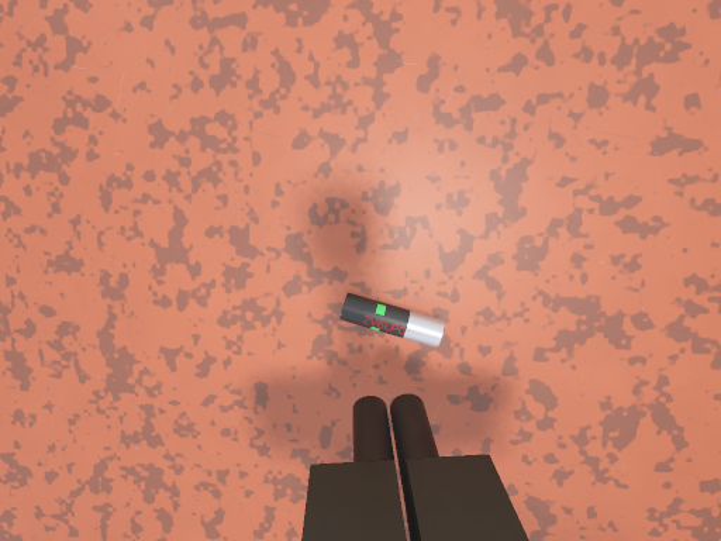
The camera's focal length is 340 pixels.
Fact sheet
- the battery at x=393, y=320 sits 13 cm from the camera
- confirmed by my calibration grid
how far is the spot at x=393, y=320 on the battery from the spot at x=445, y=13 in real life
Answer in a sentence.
Between the spot at x=393, y=320 on the battery and the spot at x=445, y=13, the distance is 11.5 cm.
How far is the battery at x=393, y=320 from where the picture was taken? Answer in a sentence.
The distance between the lens and the battery at x=393, y=320 is 13 cm.
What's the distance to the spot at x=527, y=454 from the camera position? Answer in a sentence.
The distance between the lens and the spot at x=527, y=454 is 14.4 cm.
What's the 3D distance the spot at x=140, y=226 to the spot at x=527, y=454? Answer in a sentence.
The distance from the spot at x=140, y=226 to the spot at x=527, y=454 is 19.2 cm.
